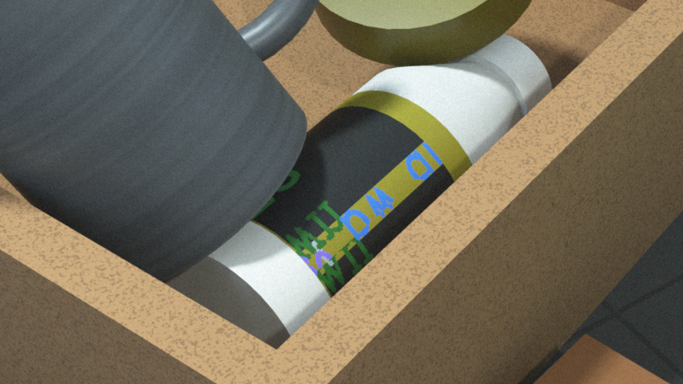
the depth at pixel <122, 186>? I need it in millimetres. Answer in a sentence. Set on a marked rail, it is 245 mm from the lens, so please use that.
In camera coordinates, pixel <122, 186> has a depth of 245 mm.
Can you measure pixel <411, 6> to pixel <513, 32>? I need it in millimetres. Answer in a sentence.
The direct distance between pixel <411, 6> and pixel <513, 32> works out to 72 mm.
